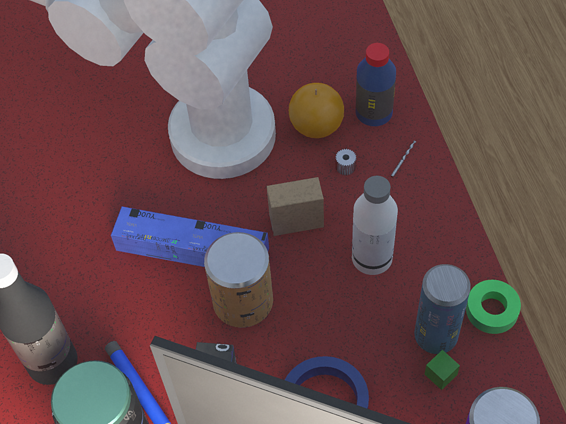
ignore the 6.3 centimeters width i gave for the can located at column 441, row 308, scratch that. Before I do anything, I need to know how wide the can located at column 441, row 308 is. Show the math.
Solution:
Depth: about 112.6 cm
Edge pixels: (419, 304), (464, 313)
Size in pixels = sqrt((464 - 419)^2 + (313 - 304)^2) = 46 px
Focal length: about 1010 px
Physical size = depth * size in pixels / focal length = 112.6 * 46 / 1010 = 5.1 cm
